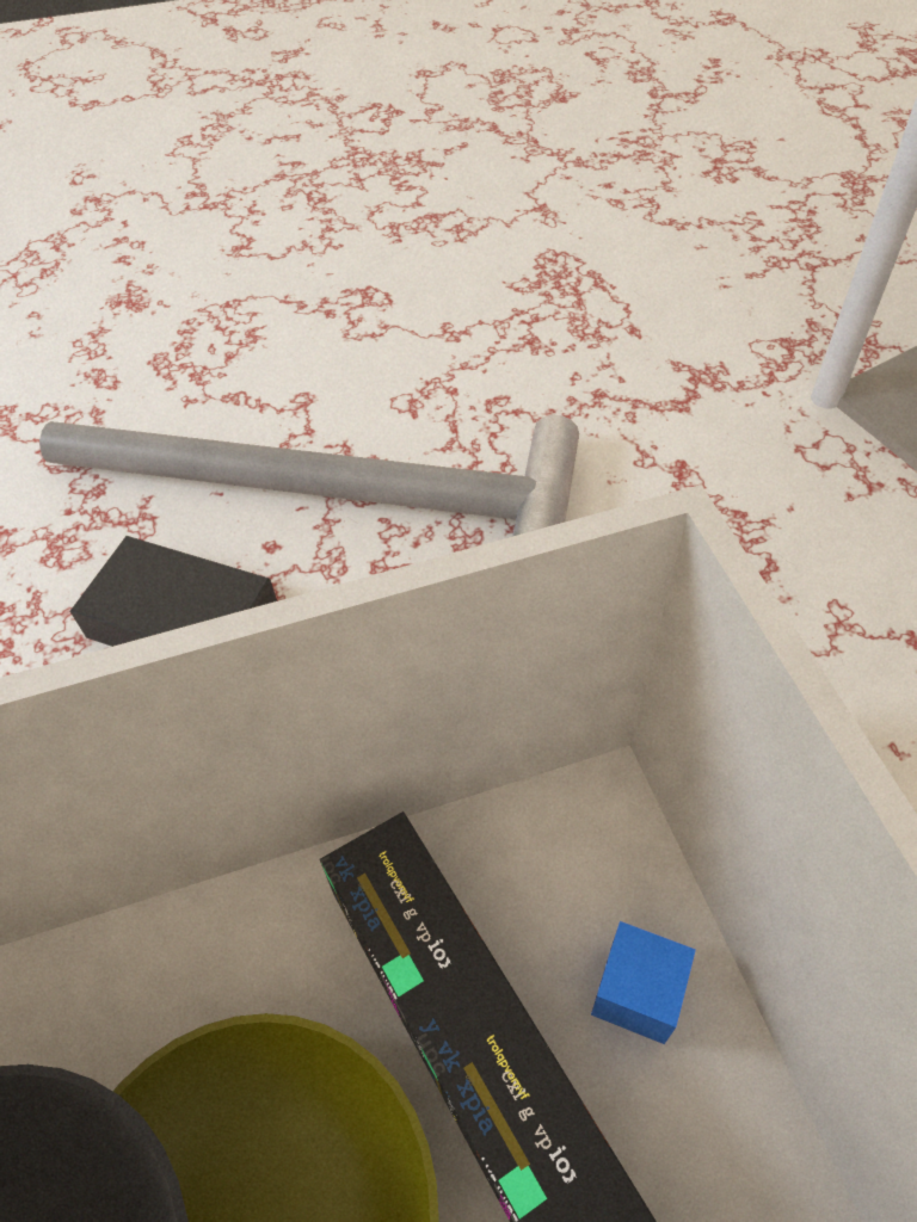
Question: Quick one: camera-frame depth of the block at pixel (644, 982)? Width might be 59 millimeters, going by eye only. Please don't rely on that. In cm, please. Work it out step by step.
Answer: Physical size ≈ 3.0 cm
Opposite edges: (604, 970), (683, 996)
Apparent size = √((683 − 604)² + (996 − 970)²) = 83 px
Focal length ≈ 960 px
Distance = focal length × physical size / apparent size = 960 × 3.0 / 83 = 34.7 cm
